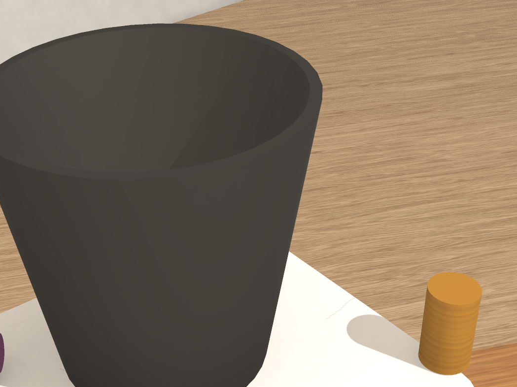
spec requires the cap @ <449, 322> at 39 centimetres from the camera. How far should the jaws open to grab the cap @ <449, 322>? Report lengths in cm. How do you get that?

Depth ≈ 24.0 cm
Opposite edges: (422, 319), (476, 327)
Size in pixels = √((476 - 422)² + (327 - 319)²) = 55 px
Focal length ≈ 890 px
True size = depth × size in pixels / focal length = 24.0 × 55 / 890 = 1.5 cm
